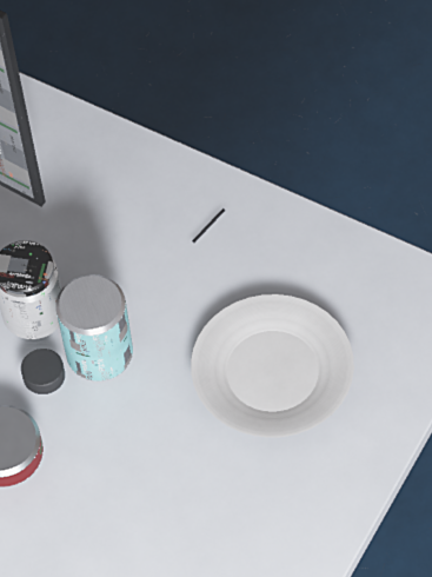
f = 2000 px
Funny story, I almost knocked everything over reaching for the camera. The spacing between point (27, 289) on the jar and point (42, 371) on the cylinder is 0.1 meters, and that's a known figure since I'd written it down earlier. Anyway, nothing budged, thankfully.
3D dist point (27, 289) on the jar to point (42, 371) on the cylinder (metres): 0.1
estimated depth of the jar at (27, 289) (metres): 2.15
